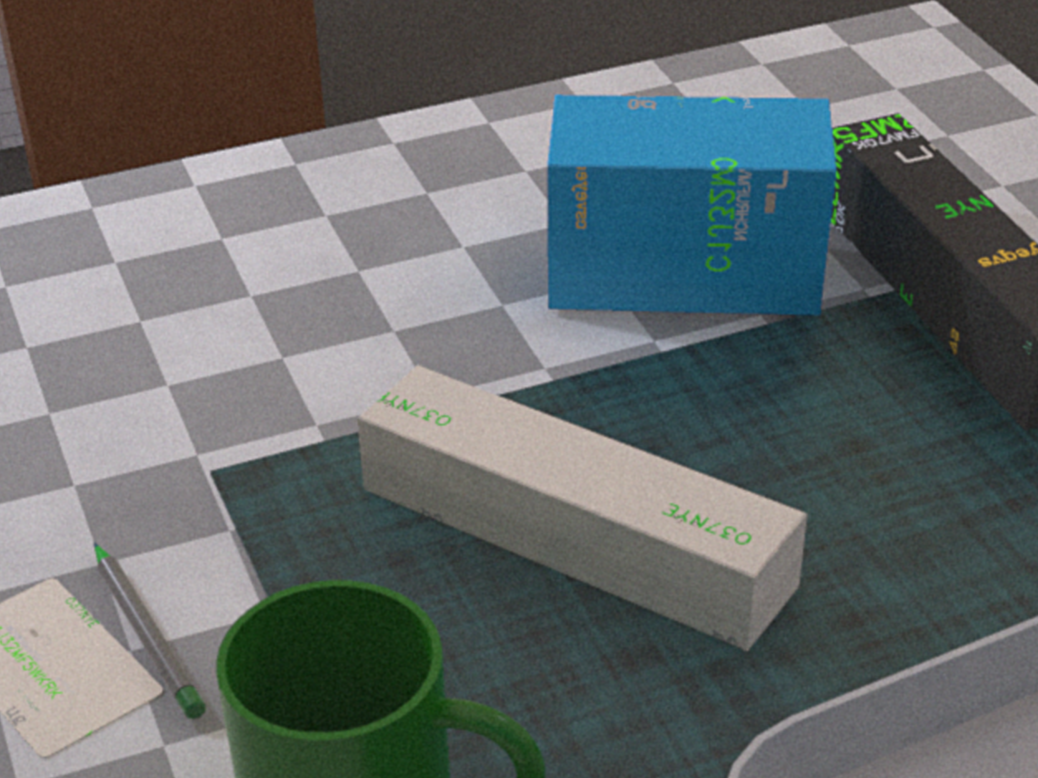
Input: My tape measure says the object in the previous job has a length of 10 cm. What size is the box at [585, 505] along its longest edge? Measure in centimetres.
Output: 19 cm
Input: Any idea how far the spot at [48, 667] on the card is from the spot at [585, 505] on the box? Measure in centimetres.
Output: 21.8 cm
